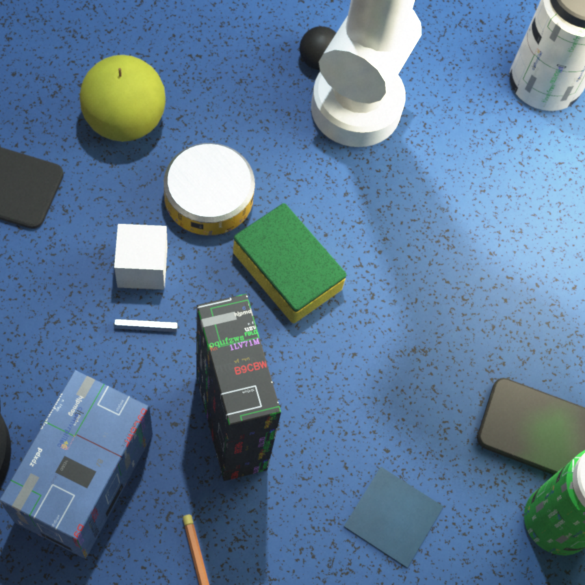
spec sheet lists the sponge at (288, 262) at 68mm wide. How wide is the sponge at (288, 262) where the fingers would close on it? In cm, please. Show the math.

Physical size ≈ 6.8 cm (your figure)
Answer: 6.8 cm
